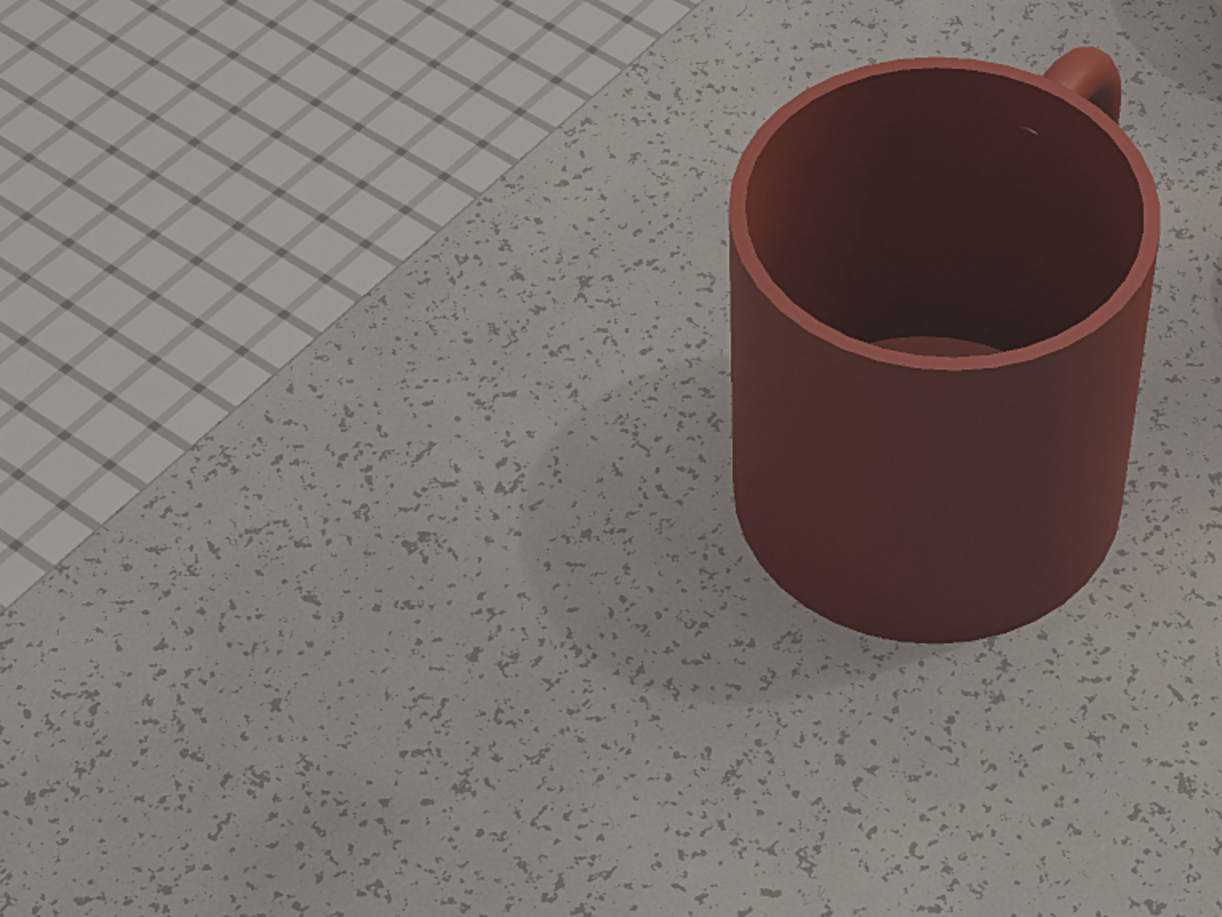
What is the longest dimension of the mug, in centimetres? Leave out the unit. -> 11.3
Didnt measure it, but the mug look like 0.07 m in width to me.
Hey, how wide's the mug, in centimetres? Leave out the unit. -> 7.7
